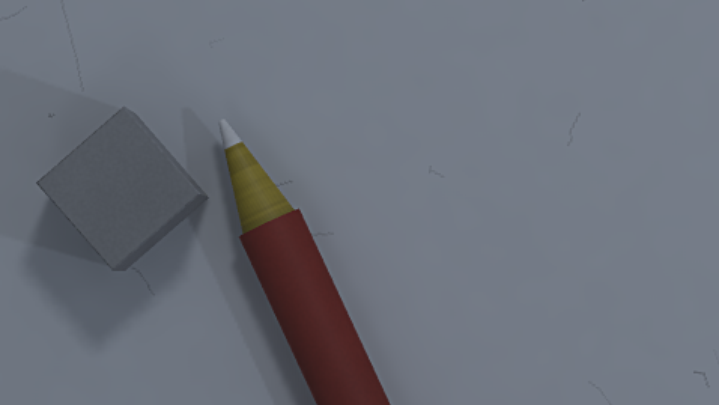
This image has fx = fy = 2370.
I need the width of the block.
0.024 metres
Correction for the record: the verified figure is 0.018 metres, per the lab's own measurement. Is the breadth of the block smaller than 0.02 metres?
yes
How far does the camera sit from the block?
0.355 metres
